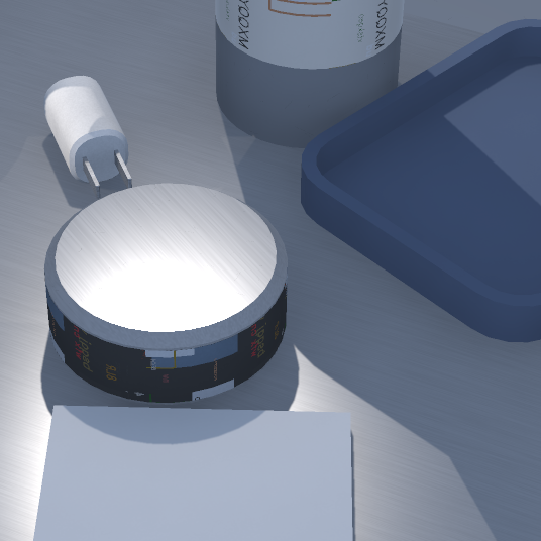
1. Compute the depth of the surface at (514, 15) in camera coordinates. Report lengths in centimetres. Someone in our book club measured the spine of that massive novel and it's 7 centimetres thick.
206 cm.
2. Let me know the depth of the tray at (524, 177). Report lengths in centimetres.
71.4 cm.
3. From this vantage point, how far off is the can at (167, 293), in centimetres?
61.5 cm.
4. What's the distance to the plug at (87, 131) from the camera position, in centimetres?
69.5 cm.
